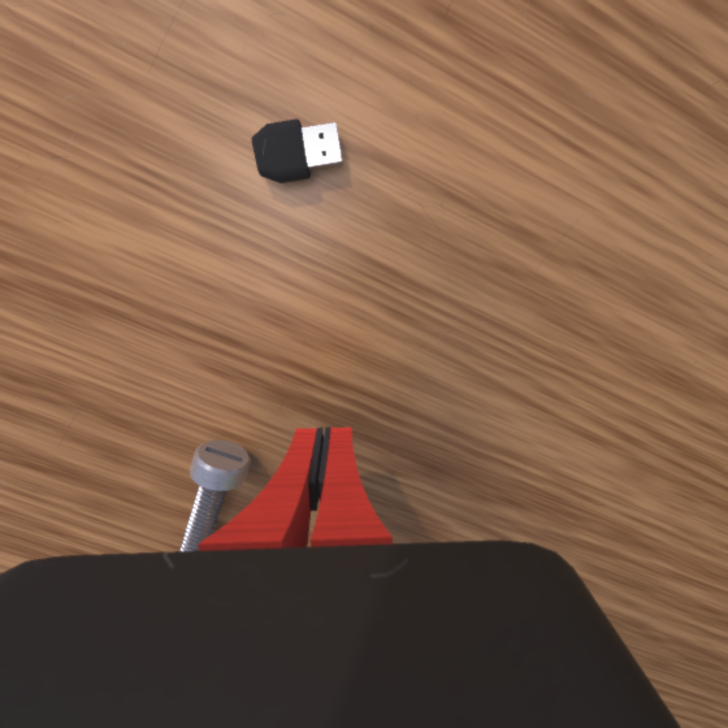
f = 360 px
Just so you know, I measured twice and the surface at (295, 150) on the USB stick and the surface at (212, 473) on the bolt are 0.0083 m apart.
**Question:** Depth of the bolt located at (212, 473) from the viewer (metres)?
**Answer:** 0.141 m

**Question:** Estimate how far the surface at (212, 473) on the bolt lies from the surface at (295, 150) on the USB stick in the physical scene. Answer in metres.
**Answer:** I think there's been a mix-up: it looks like 0.122 m, not 0.0083 m.

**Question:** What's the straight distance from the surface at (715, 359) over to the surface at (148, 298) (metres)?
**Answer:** 0.239 m

